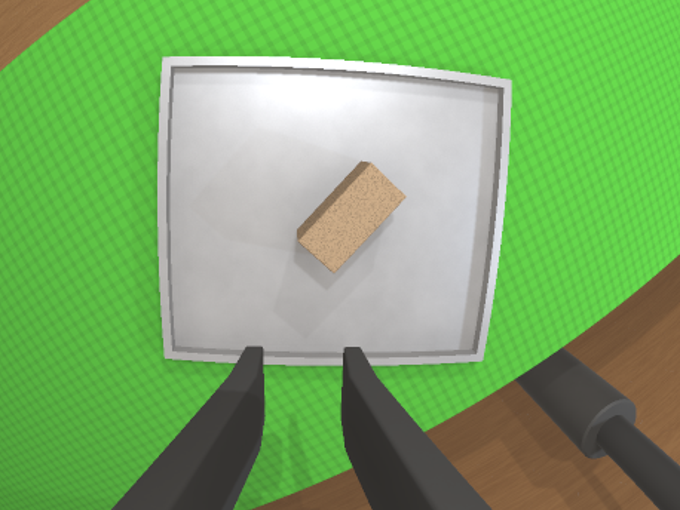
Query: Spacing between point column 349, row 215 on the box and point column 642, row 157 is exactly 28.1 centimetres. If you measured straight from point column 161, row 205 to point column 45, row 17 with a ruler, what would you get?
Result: 95.1 centimetres
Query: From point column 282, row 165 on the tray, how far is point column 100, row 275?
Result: 16.2 centimetres
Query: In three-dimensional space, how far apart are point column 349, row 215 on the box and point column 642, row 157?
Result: 28.1 centimetres
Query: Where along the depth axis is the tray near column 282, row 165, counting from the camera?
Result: 29.7 centimetres
